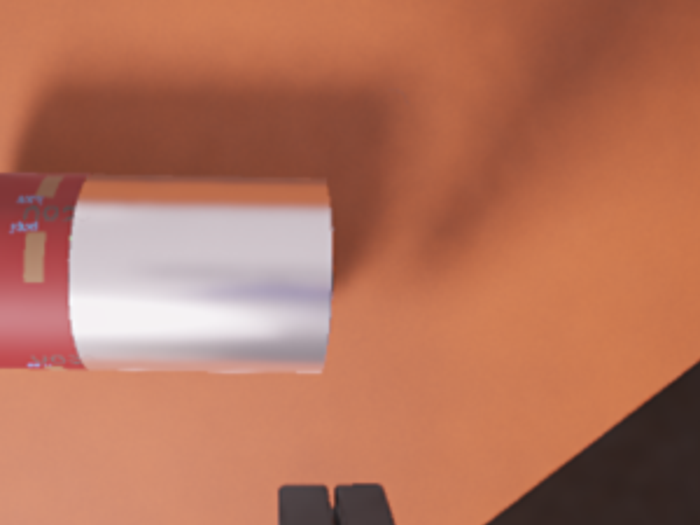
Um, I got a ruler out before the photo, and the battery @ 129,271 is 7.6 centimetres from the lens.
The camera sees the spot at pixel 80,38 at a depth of 9.3 centimetres.
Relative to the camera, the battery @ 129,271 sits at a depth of 7.6 centimetres.
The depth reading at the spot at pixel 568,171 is 10.6 centimetres.
